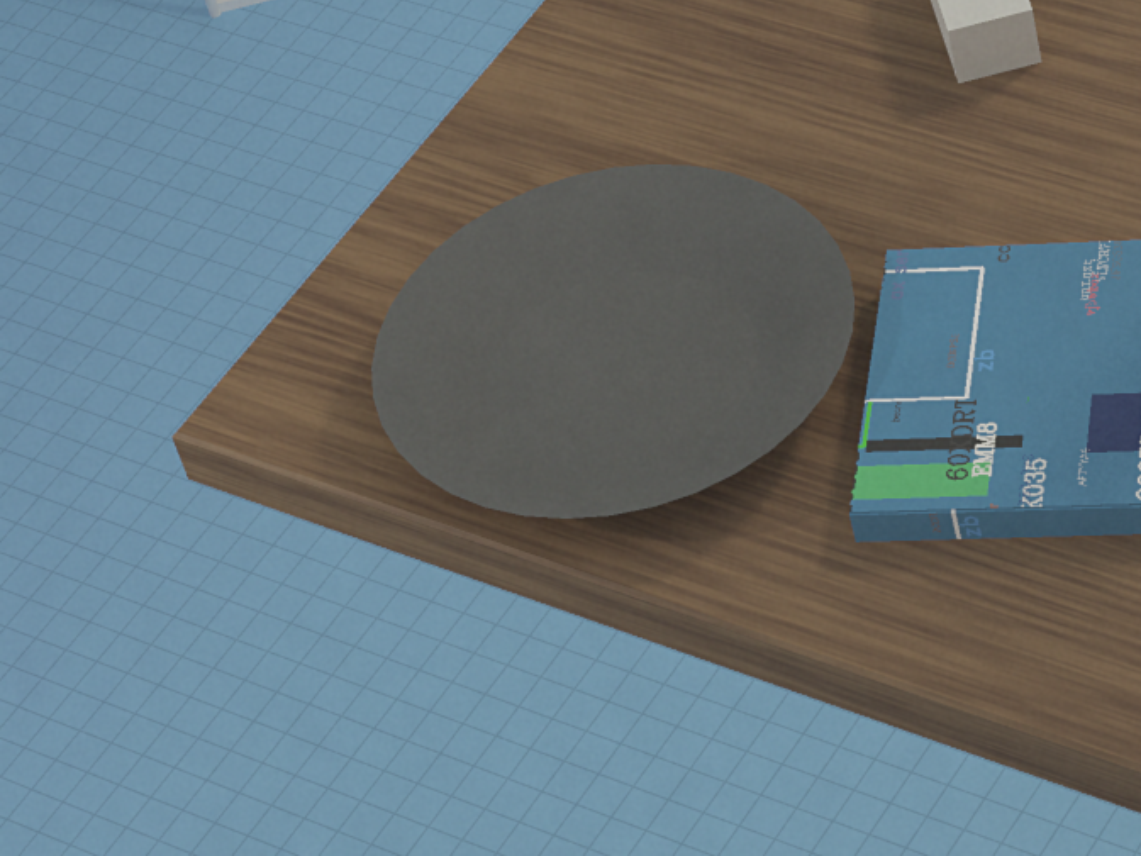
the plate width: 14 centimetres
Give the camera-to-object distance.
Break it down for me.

Physical size = 14.0 cm (as stated)
Edge pixels: (379, 418), (844, 264)
Size in the image = √((844 - 379)² + (418 - 264)²) = 490 px
Focal length ≈ 4440 px
Depth = focal length × physical size / size in the image = 4440 × 14.0 / 490 = 126.9 cm
